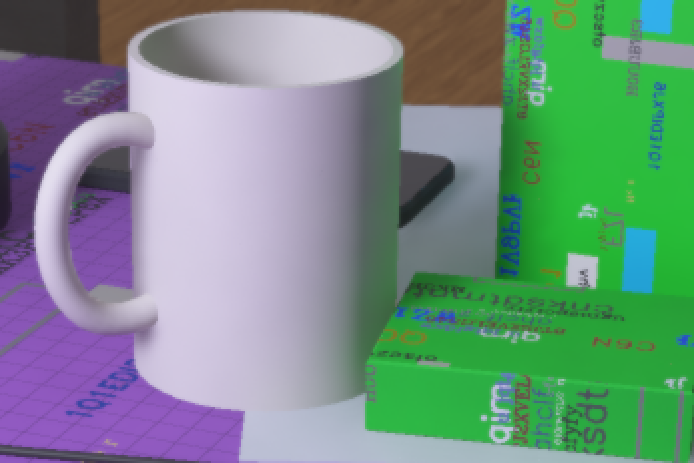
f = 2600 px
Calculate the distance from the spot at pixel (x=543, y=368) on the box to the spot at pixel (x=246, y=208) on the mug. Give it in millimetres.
Roughly 98 mm.
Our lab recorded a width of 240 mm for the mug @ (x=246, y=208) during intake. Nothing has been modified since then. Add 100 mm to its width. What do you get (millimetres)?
That comes to 340 mm.
